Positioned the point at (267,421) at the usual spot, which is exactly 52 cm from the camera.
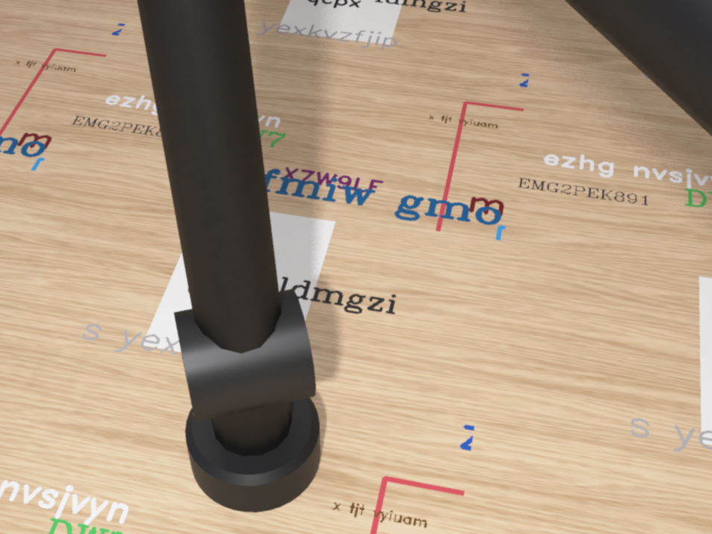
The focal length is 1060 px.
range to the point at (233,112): 42 cm.
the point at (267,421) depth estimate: 52 cm.
